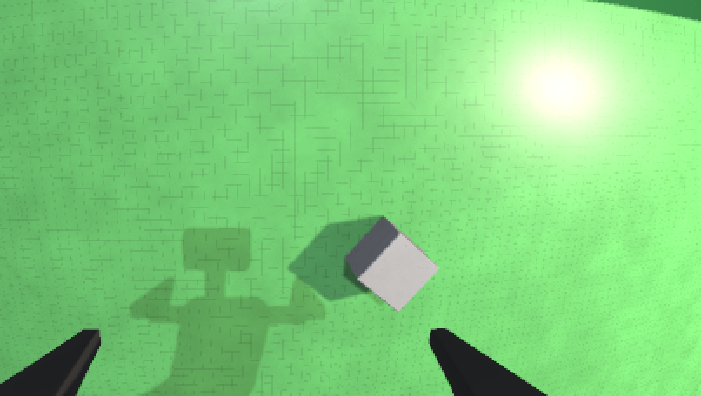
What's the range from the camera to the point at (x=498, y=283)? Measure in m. 0.435
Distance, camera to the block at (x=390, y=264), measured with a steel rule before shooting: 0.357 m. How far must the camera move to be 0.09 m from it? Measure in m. 0.267
